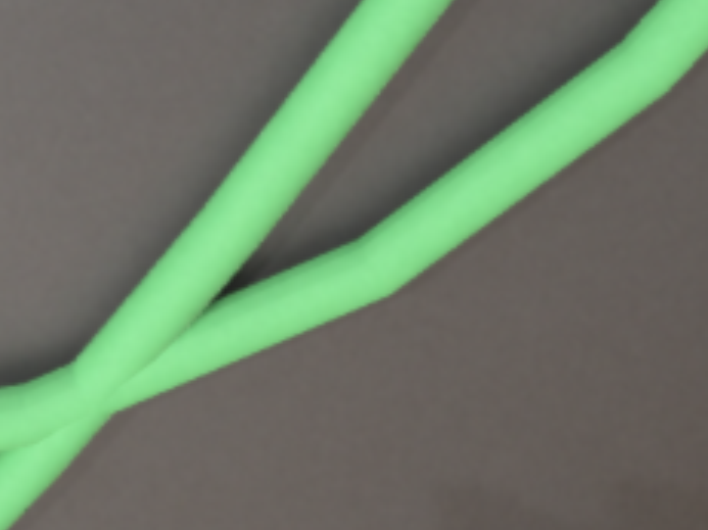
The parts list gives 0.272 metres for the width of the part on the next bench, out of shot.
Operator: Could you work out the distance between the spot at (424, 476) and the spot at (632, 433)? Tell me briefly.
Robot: Around 0.026 metres, point to point.
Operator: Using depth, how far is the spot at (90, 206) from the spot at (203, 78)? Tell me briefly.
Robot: Straight line: 0.019 metres.
